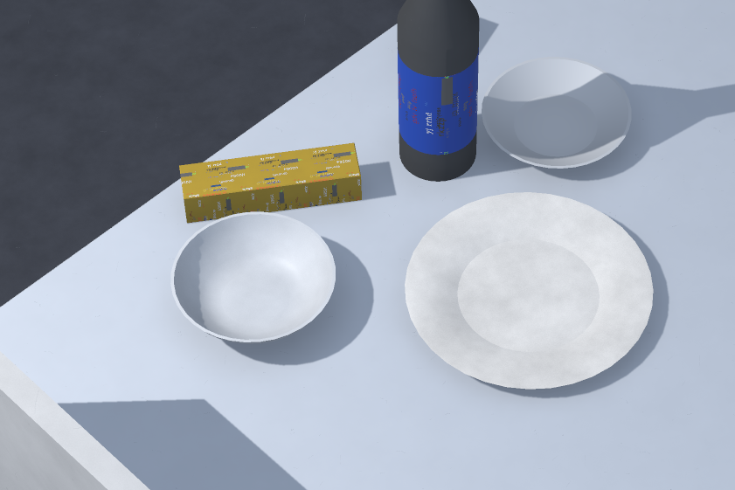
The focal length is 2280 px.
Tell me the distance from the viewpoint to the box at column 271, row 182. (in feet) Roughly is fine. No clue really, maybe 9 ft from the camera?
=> 7 ft, roughly.
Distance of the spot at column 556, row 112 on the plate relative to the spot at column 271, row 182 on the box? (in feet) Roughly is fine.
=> Close to 1 ft.
